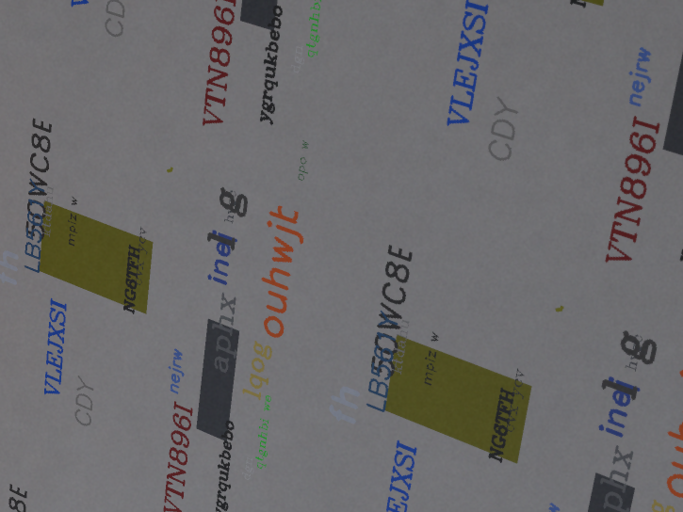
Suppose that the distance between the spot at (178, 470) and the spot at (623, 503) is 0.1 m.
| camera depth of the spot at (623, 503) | 0.31 m |
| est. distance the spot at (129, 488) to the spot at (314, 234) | 0.08 m |
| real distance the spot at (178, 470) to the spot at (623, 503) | 0.1 m |
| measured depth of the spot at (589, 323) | 0.3 m |
